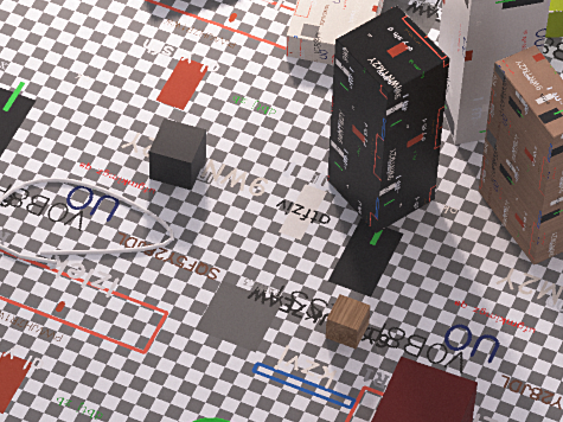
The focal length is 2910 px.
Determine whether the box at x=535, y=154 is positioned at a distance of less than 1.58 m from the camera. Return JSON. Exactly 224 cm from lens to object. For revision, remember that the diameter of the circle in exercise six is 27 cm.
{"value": false}
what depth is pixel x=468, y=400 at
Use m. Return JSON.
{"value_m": 2.18}
